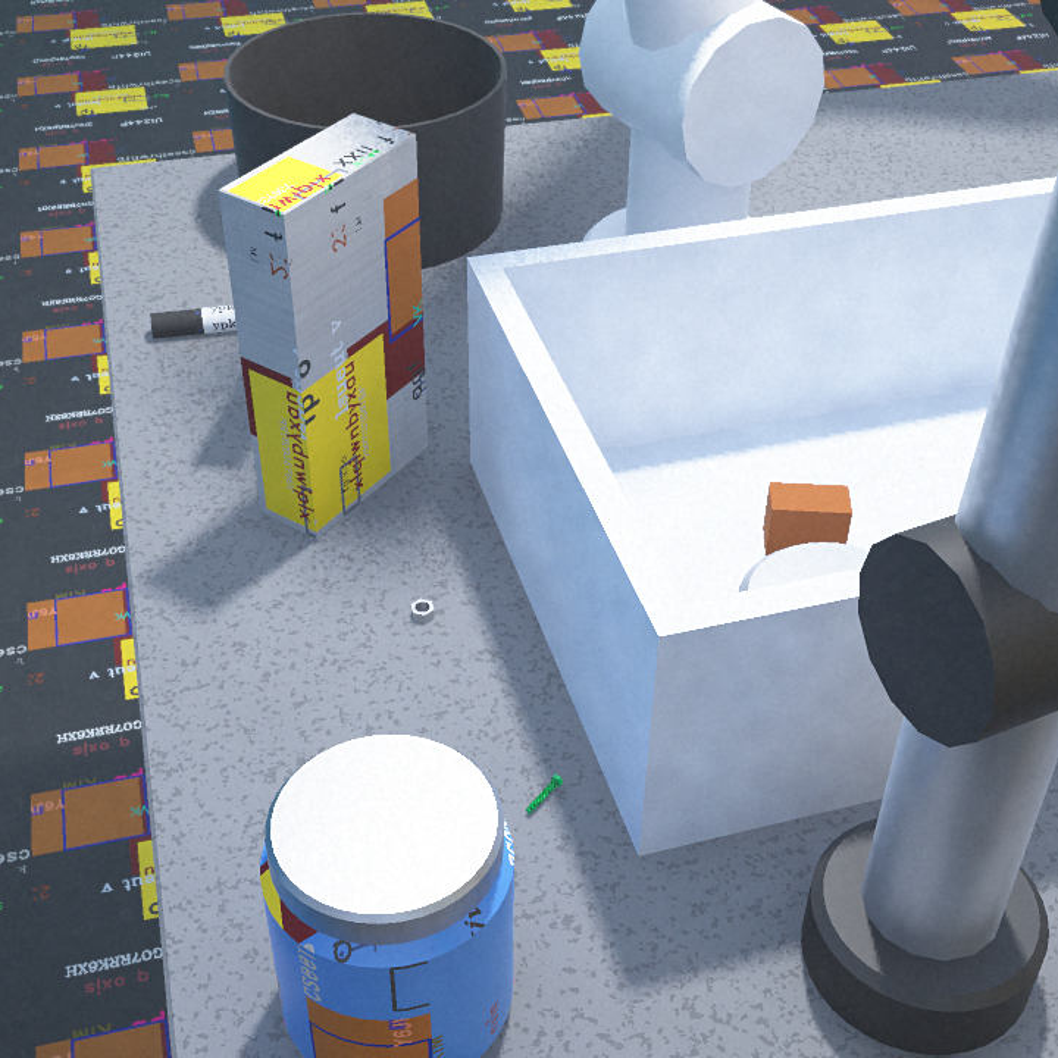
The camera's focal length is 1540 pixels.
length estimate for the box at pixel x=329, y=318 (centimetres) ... 18.5
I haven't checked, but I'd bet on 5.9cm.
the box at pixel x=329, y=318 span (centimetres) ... 18.5
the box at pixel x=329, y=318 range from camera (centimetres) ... 68.1
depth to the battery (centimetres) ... 86.4
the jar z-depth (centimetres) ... 46.4
